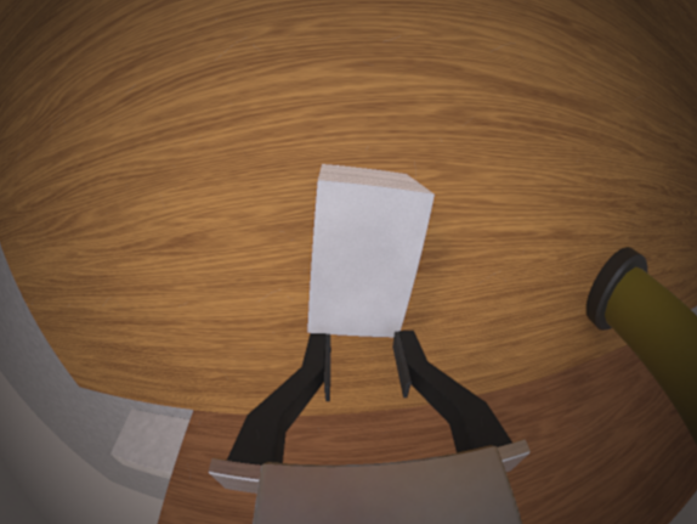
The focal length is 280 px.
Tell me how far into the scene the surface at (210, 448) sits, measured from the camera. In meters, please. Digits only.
0.485
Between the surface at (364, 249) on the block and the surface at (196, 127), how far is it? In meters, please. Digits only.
0.118
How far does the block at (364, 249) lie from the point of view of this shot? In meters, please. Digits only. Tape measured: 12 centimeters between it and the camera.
0.12
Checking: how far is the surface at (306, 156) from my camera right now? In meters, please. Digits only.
0.145
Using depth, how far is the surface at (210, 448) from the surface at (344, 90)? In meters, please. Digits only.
0.678
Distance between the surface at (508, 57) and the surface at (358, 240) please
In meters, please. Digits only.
0.144
